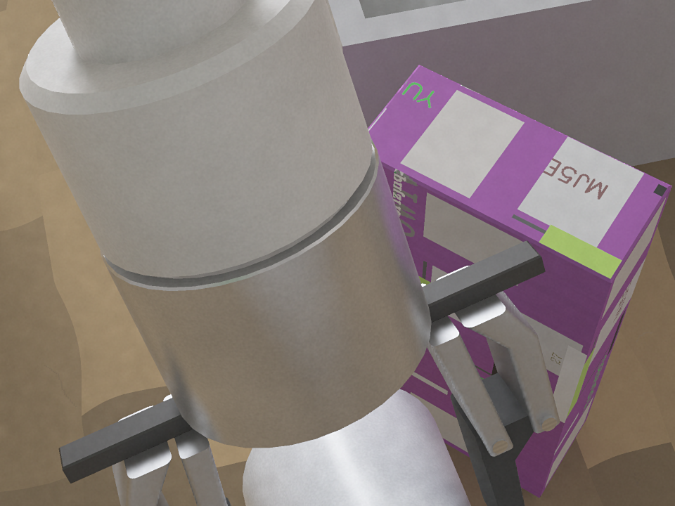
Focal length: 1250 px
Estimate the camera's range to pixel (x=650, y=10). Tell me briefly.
The camera is 492 millimeters from pixel (x=650, y=10).
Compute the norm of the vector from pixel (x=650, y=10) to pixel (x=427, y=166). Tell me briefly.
My estimate is 164 millimeters.
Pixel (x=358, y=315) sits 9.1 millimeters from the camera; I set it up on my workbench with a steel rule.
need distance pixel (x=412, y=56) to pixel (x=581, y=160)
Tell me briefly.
About 122 millimeters.
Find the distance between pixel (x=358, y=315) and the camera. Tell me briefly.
About 284 millimeters, going by the photo. Is 9.1 millimeters a typo?
